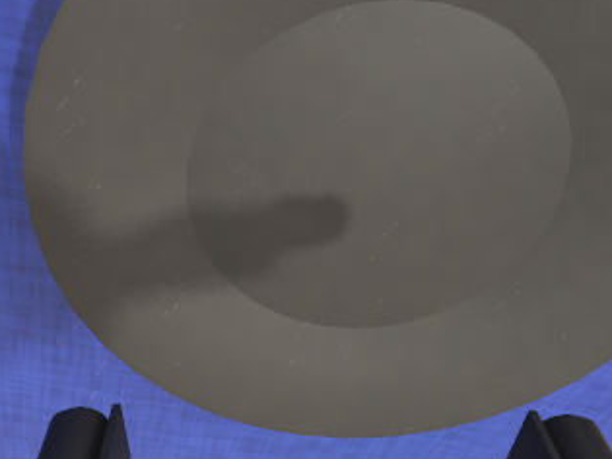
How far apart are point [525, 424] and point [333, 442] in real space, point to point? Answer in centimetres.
17.4 cm.
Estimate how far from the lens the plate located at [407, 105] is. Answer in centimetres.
16.7 cm.
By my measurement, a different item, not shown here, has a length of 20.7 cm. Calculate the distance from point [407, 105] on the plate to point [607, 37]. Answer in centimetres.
5.4 cm.
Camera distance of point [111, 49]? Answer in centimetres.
13.6 cm.
